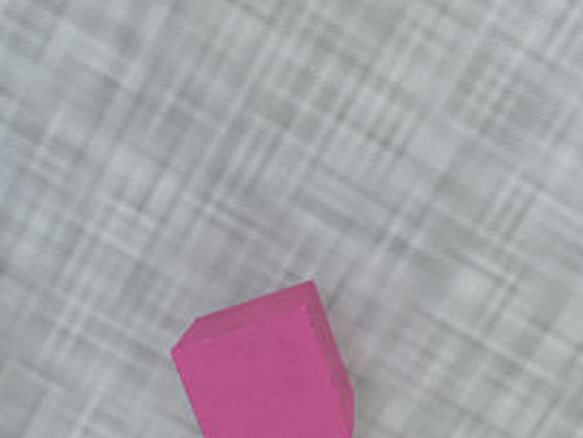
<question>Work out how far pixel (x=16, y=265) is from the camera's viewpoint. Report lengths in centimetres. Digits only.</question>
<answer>19.7</answer>
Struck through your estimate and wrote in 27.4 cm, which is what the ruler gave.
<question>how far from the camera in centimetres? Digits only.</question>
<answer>27.4</answer>
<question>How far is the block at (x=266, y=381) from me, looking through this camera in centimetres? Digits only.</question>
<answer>23.1</answer>
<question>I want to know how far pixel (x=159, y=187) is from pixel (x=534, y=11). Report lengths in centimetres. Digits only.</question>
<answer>12.7</answer>
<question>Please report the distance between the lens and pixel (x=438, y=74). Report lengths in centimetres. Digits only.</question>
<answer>25.7</answer>
